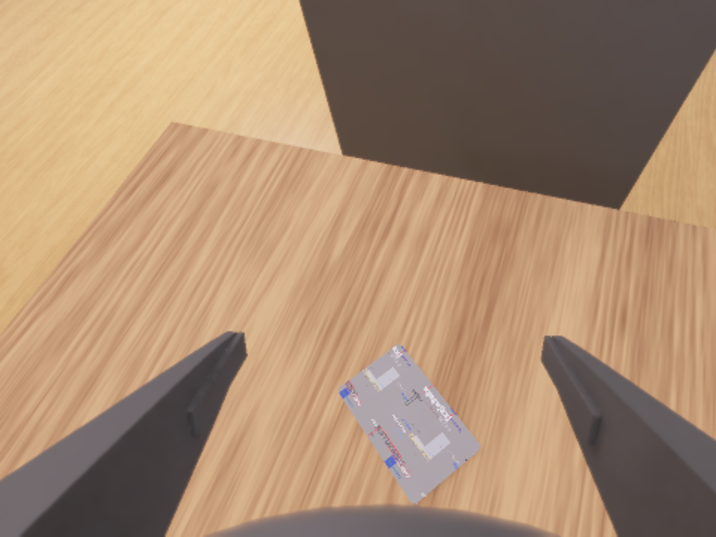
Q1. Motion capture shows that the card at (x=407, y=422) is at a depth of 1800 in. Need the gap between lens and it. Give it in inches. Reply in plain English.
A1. About 10.8 in, going by the photo. Is 1800 in a typo?

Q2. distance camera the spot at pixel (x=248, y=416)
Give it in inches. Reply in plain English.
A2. The depth is 11.6 in.

